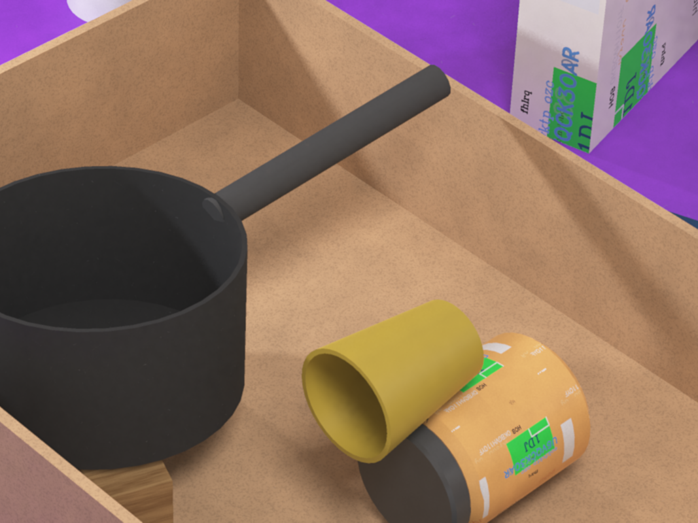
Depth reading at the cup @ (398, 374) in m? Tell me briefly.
Estimated at 1.41 m.
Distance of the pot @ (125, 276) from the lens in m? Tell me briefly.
Approximately 1.59 m.
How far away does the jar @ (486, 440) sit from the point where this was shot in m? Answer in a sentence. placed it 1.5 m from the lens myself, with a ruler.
The answer is 1.5 m.
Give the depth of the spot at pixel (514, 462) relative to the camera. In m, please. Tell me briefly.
1.51 m.
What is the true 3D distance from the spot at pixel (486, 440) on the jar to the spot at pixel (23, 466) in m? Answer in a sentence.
I get 0.26 m.
